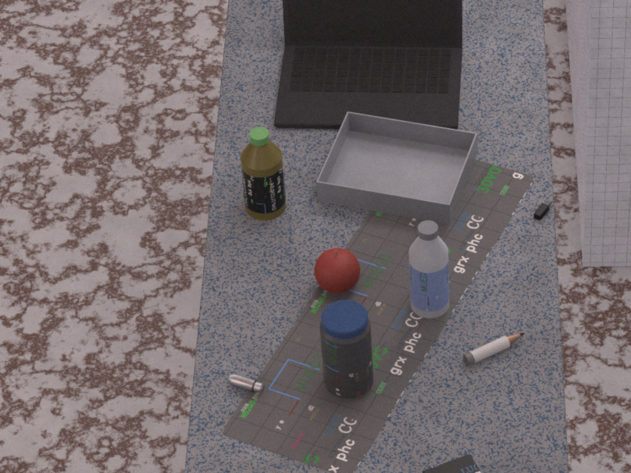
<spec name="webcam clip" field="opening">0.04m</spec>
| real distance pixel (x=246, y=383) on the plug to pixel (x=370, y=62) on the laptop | 0.75m |
